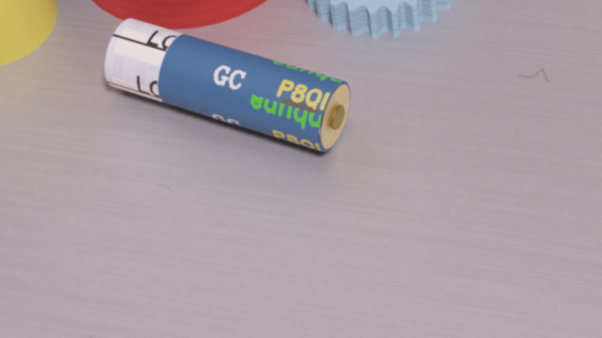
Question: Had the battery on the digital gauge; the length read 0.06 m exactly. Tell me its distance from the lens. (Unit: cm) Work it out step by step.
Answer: Physical size ≈ 6.0 cm, as given
Edges: (108, 47), (346, 120)
Size in pixels = √((346 − 108)² + (120 − 47)²) = 249 px
Focal length ≈ 2070 px
Depth = focal length × physical size ÷ size in pixels = 2070 × 6.0 ÷ 249 = 49.9 cm
